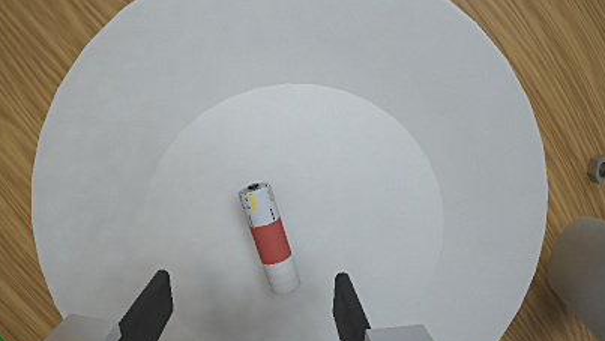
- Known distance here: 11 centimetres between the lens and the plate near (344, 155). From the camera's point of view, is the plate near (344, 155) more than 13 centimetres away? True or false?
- false
